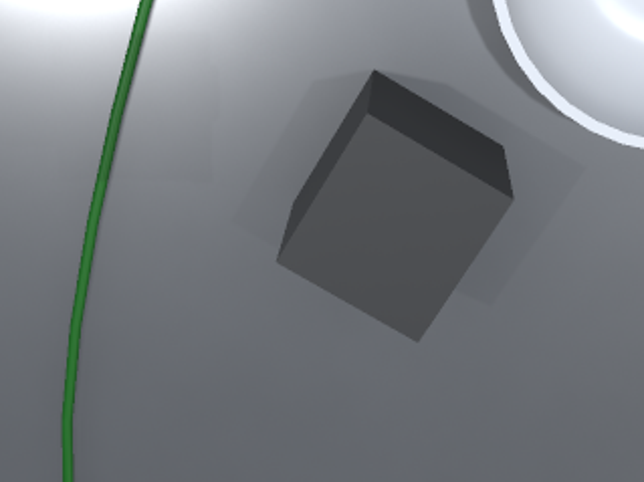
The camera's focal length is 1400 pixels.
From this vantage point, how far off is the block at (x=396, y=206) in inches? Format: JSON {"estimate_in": 13.8}
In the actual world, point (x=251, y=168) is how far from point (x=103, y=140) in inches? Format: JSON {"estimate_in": 1.7}
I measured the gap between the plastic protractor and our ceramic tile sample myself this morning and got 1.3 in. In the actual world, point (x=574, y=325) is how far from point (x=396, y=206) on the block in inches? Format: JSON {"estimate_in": 3.5}
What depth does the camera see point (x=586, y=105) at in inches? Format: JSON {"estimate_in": 14.6}
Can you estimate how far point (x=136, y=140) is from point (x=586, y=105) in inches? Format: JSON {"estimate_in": 5}
